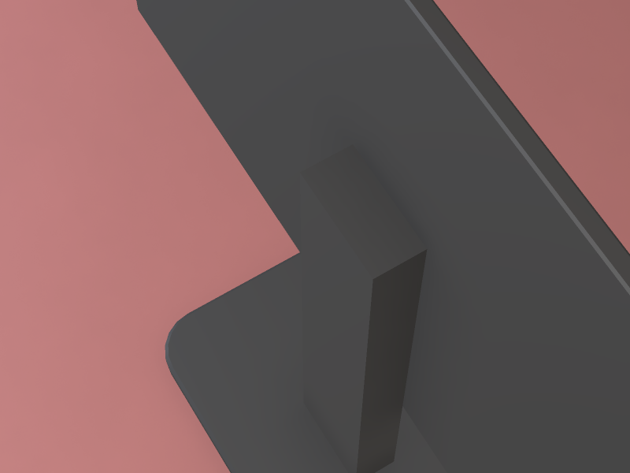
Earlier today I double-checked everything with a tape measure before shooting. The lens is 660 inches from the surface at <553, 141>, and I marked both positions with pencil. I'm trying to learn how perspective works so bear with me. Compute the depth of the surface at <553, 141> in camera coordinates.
I think there's been a mix-up: it looks like 36.6 inches, not 660 inches.
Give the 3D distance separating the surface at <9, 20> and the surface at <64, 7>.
1.4 inches
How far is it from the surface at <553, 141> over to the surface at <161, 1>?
10.8 inches
